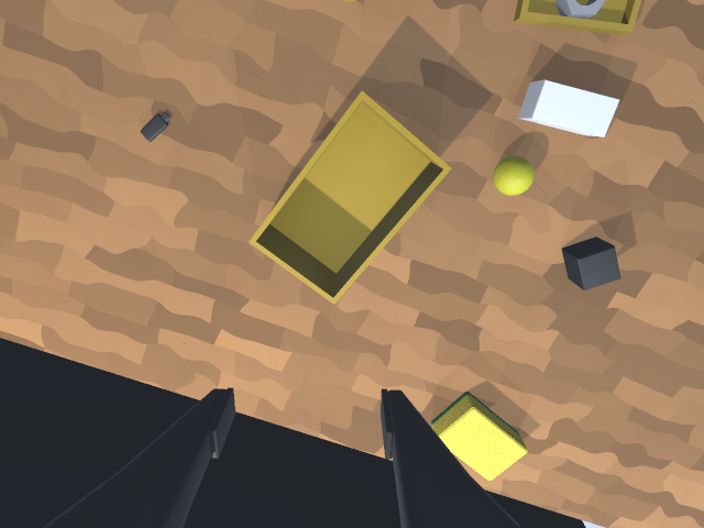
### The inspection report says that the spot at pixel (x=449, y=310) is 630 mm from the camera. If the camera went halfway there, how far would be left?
315 mm

